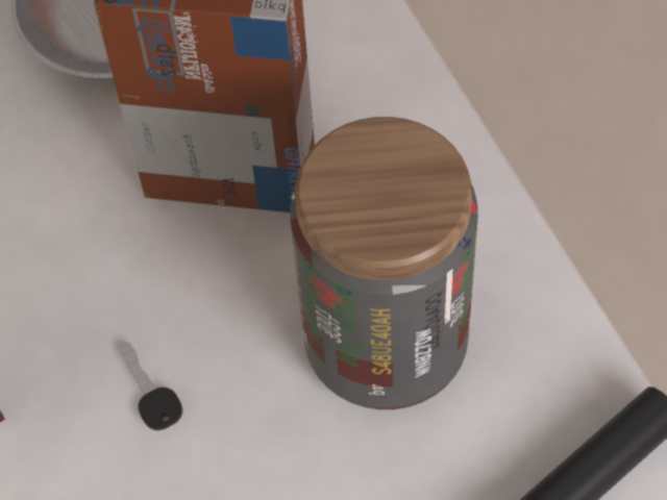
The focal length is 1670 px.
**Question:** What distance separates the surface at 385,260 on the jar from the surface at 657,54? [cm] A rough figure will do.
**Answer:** 129 cm

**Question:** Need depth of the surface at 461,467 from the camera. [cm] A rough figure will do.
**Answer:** 81 cm

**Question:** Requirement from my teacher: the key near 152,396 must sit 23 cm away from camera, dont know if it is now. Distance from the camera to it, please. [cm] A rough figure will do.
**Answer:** 83 cm

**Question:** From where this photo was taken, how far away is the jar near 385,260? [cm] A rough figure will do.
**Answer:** 70 cm

